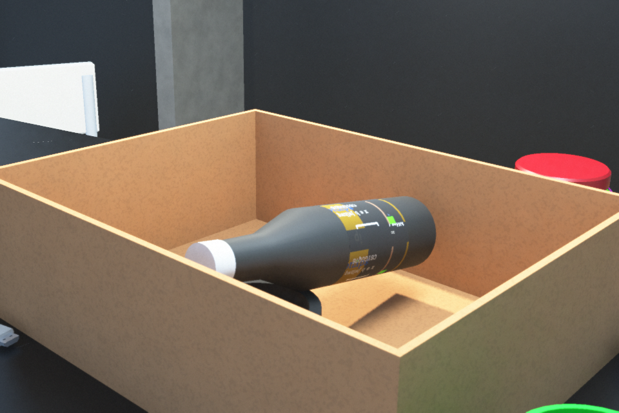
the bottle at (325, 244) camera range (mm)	566
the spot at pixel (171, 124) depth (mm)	2512
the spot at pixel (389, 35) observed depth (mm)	3439
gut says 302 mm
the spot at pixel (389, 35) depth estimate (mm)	3439
